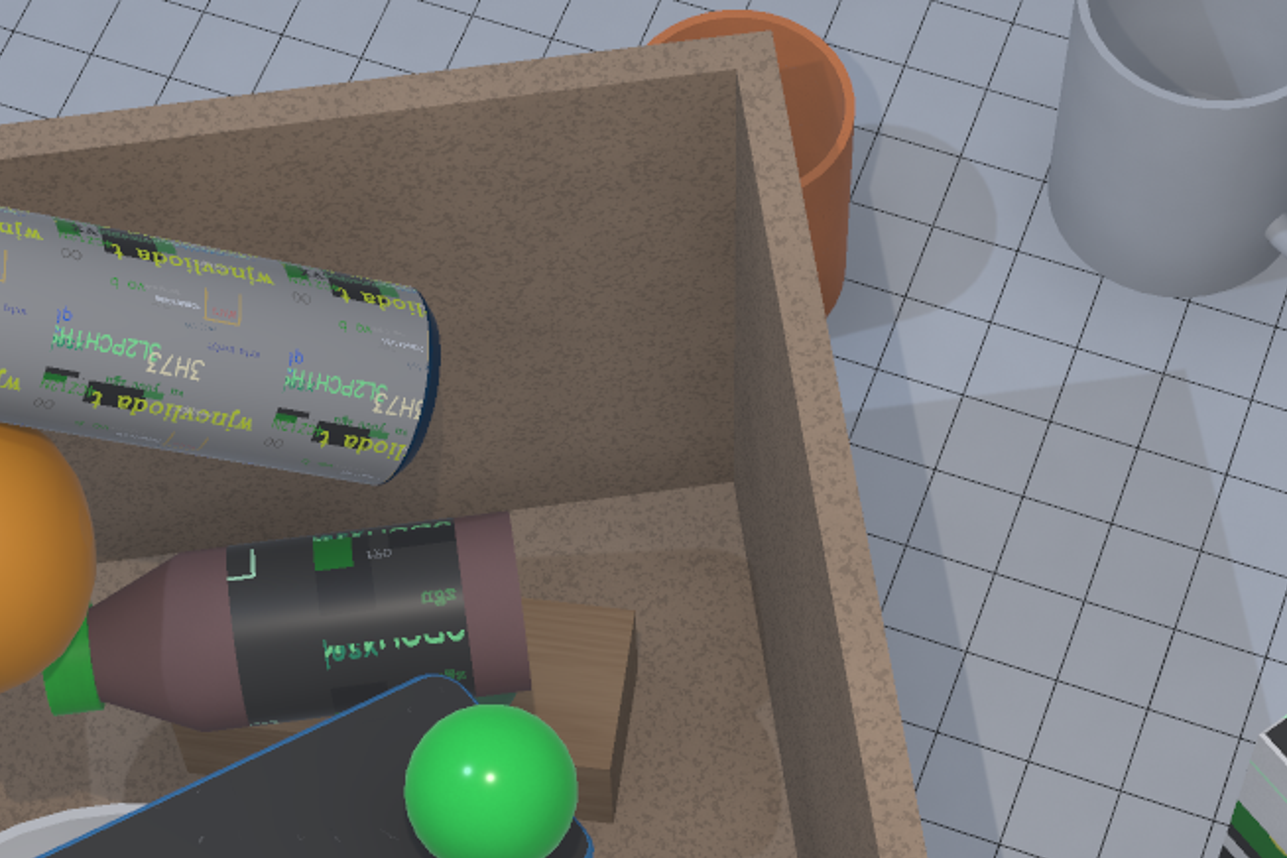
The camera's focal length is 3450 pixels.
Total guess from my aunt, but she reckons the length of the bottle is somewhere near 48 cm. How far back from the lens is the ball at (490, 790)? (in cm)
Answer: 83.3
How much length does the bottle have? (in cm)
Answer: 12.4
